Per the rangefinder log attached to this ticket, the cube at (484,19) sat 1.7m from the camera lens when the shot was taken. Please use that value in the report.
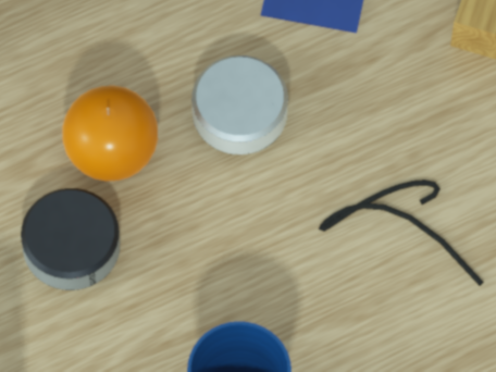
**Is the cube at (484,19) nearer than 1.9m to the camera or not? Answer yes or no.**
Yes

